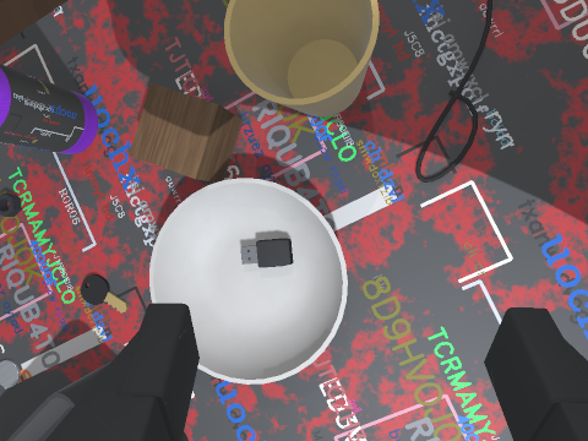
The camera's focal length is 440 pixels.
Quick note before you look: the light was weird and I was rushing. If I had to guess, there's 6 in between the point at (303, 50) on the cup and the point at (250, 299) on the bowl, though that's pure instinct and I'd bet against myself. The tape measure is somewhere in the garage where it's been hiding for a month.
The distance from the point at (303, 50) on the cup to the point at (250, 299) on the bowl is 7 in.
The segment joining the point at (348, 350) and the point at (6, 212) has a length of 11 in.
